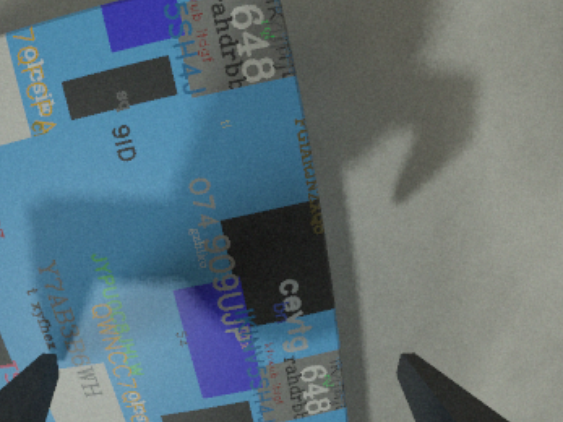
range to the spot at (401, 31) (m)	0.17
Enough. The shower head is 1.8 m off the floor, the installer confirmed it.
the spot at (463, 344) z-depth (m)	0.212
